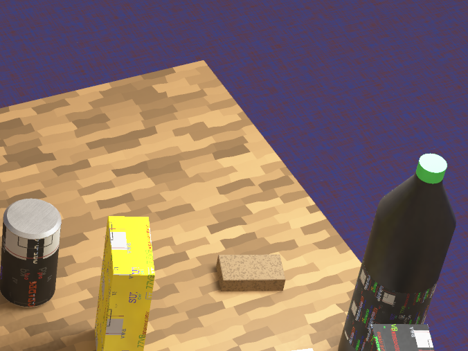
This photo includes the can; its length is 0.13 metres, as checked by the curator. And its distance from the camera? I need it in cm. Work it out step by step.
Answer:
Actual span ≈ 13.0 cm (given)
Edges: (27, 307), (33, 198)
Span in the image = sqrt((33 - 27)^2 + (307 - 198)^2) = 109 px
Focal length ≈ 1660 px
Distance from the camera = focal length * actual span / span in the image = 1660 * 13.0 / 109 = 198.0 cm
